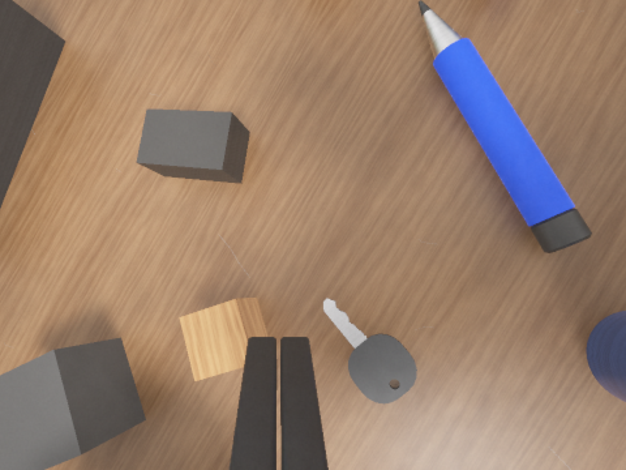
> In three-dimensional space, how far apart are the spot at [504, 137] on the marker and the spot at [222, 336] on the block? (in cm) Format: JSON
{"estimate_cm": 13}
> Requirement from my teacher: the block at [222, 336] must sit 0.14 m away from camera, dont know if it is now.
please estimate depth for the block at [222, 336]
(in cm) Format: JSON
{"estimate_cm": 15.1}
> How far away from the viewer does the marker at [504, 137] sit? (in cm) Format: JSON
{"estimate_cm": 15.1}
